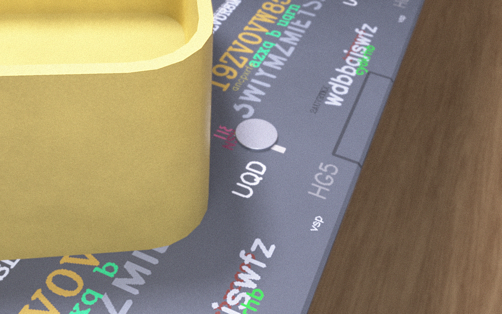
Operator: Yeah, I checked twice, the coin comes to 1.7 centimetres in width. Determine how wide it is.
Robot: 1.7 centimetres.
